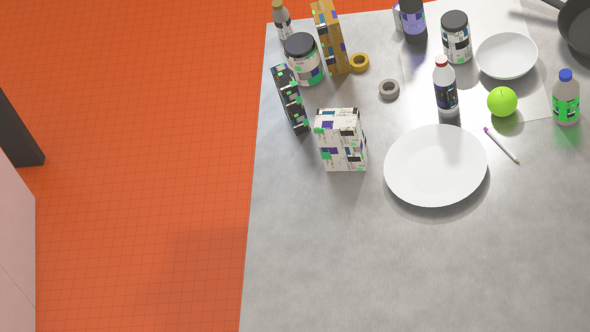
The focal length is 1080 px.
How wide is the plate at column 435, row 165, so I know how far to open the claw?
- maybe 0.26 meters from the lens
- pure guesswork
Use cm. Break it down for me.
Depth ~ 254.0 cm
Edge pixels: (383, 165), (486, 165)
Apparent span = 486 - 383 = 103 px
Physical span = depth * apparent span / focal length = 254.0 * 103 / 1080 = 24.2 cm
